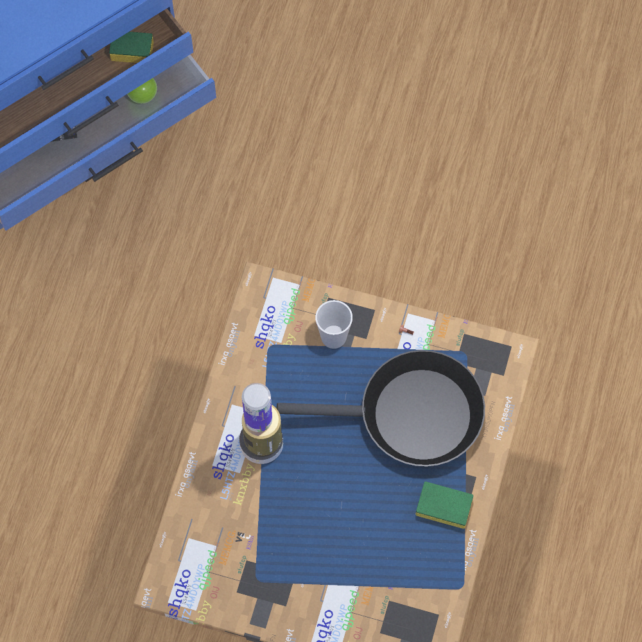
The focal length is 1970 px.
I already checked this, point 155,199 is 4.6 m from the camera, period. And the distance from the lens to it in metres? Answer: 4.6 m.
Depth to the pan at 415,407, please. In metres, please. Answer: 3.61 m.
